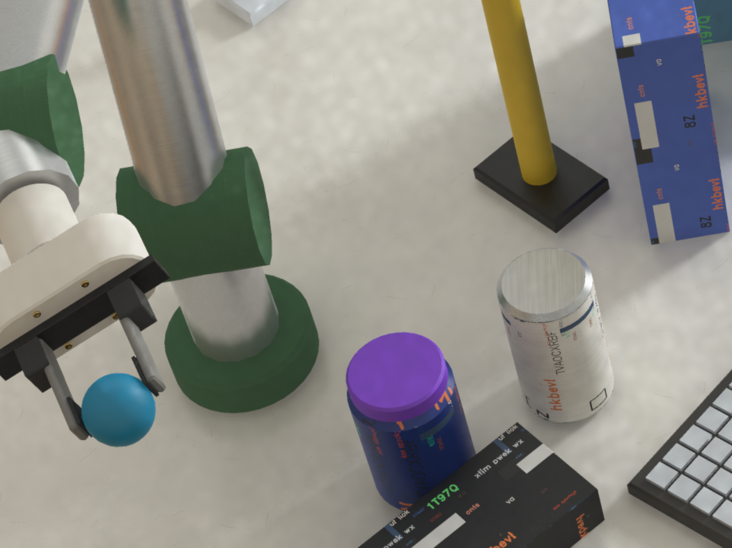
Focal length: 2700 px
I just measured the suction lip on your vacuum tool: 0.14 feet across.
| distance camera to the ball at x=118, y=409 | 5 feet |
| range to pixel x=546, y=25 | 7 feet |
